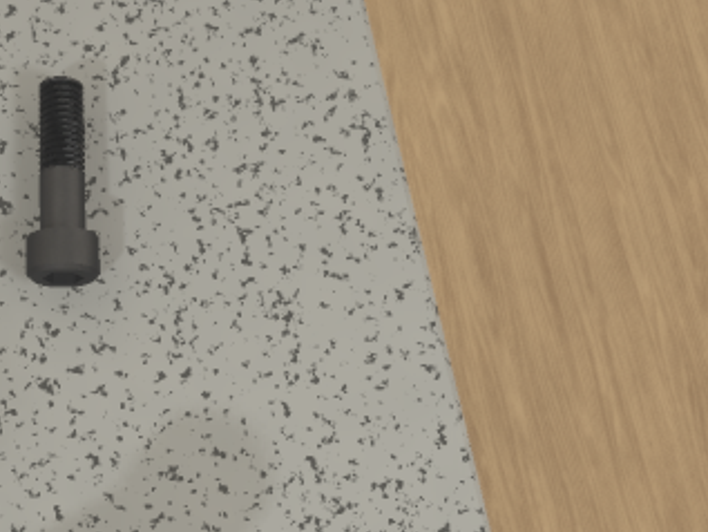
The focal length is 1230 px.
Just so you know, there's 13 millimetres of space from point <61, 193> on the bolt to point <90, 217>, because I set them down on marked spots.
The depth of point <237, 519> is 239 millimetres.
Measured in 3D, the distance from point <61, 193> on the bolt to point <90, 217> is 13 millimetres.
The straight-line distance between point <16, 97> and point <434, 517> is 124 millimetres.
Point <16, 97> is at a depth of 259 millimetres.
